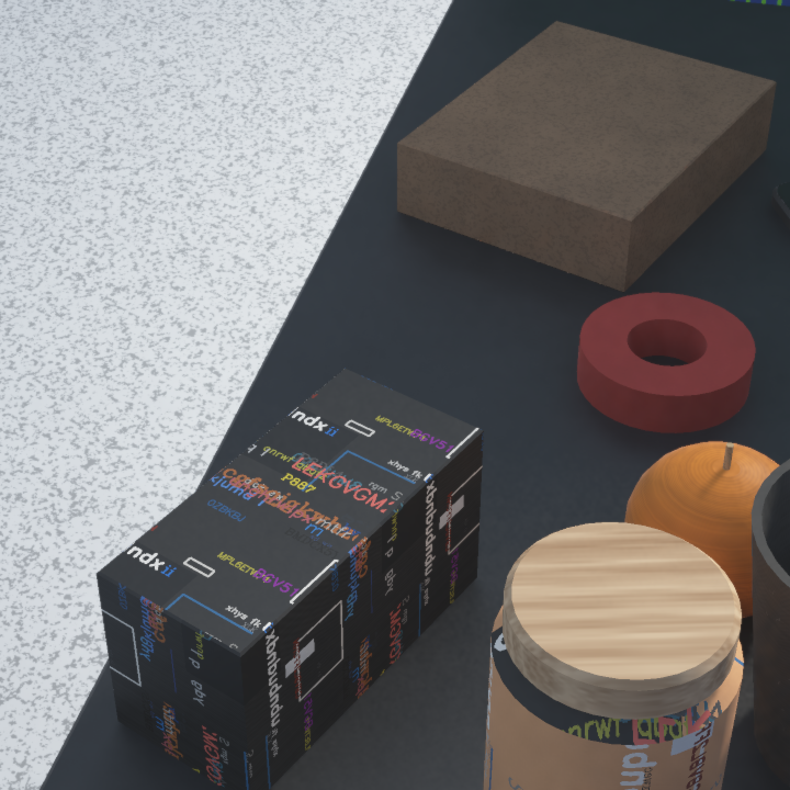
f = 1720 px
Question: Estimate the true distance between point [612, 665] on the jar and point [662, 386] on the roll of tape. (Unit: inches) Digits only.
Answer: 10

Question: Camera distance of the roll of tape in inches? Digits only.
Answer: 26.7

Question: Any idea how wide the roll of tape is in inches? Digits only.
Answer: 2.7

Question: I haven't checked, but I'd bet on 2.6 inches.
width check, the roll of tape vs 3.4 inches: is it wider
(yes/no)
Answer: No

